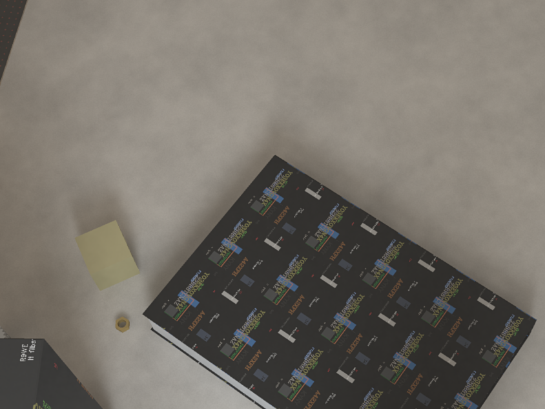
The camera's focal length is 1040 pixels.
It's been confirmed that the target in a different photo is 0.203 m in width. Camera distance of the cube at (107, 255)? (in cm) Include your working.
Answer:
Actual size ~ 3.4 cm
Opposite edges: (86, 265), (128, 246)
Size in pixels = sqrt((128 - 86)**2 + (265 - 246)**2) = 46 px
Distance = focal length * actual size / size in pixels = 1040 * 3.4 / 46 = 76.9 cm
